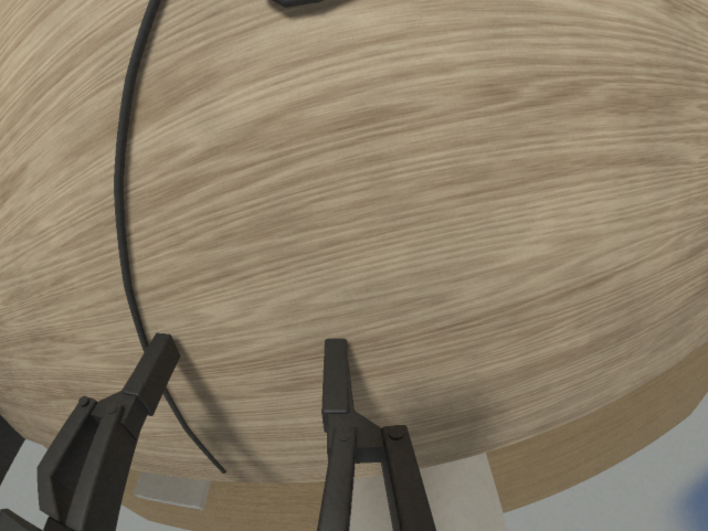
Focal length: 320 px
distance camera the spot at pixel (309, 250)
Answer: That's 10.5cm.
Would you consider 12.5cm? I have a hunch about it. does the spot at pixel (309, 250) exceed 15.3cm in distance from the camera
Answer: no
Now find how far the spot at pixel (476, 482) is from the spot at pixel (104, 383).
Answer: The distance is about 161.6cm.
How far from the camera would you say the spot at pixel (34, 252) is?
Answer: 9.9cm from the camera.
